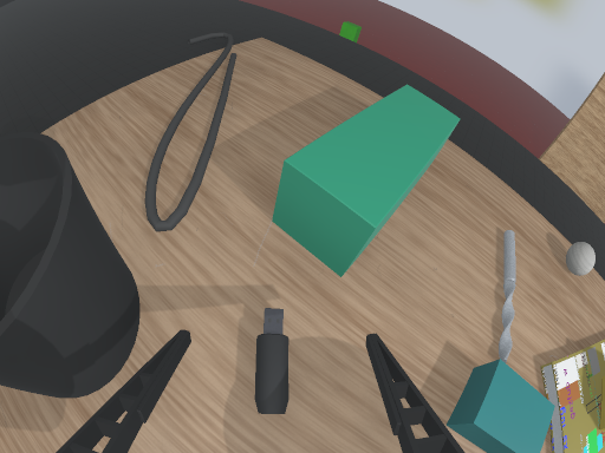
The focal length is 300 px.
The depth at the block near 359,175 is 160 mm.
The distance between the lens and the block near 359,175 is 160 mm.
